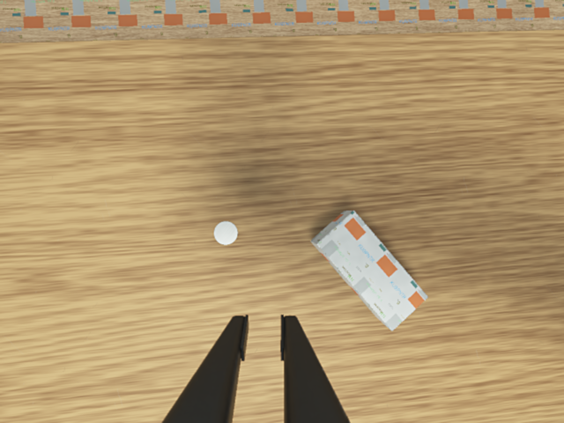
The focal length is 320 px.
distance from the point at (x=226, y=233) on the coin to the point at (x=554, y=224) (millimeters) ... 397
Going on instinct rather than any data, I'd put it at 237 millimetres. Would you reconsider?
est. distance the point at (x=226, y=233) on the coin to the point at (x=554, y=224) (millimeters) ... 397
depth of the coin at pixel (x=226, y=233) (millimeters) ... 354
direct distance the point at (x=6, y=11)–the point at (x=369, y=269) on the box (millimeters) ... 1576
